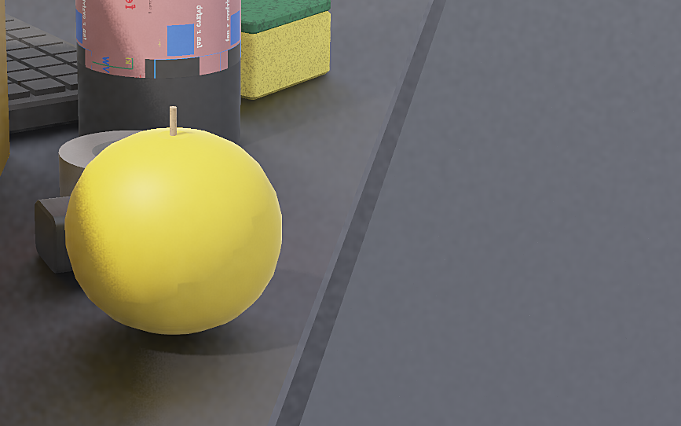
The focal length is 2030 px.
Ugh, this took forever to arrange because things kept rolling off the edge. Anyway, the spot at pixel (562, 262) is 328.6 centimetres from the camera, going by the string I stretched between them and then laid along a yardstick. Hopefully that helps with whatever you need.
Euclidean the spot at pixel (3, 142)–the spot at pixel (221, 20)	11.2 centimetres
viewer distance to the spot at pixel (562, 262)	328.6 centimetres
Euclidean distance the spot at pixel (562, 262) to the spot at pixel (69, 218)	261.4 centimetres
